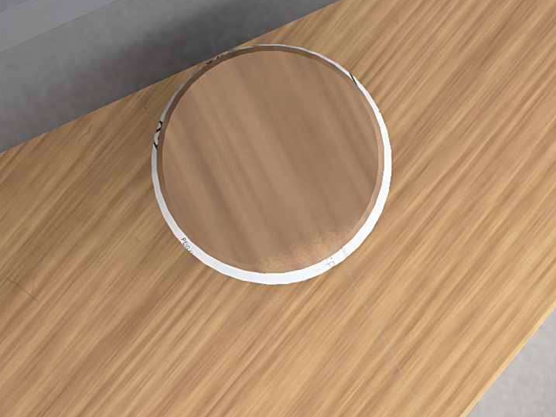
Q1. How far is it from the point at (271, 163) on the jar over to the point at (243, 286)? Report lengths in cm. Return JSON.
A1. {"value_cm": 11.6}

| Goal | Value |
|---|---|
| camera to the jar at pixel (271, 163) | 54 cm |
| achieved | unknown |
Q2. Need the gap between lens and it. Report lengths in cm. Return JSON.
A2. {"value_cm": 51.4}

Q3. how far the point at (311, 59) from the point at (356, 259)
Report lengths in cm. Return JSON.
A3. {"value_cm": 12.6}

